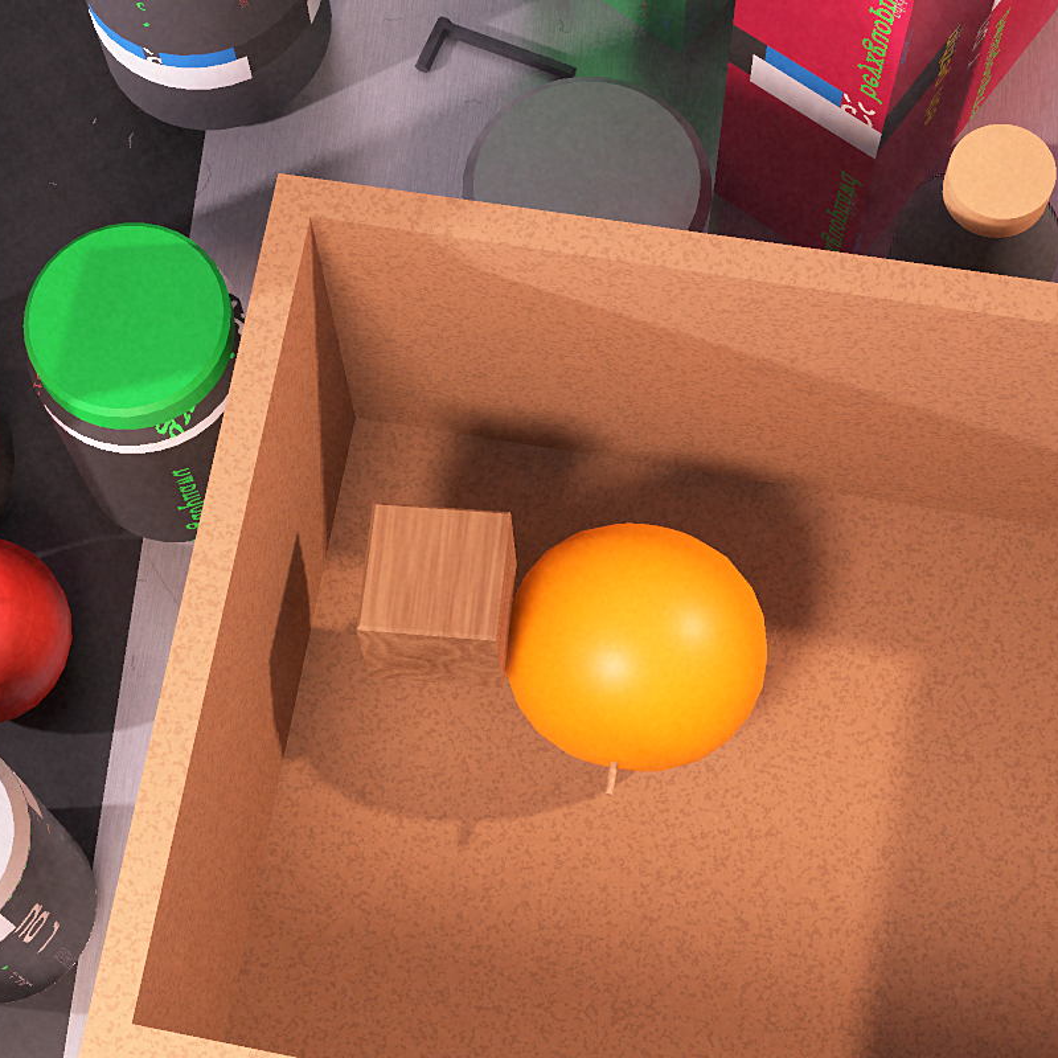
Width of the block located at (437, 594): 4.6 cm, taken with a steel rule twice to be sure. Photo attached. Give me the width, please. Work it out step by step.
True span ~ 4.6 cm, as given
So the width is 4.6 cm.
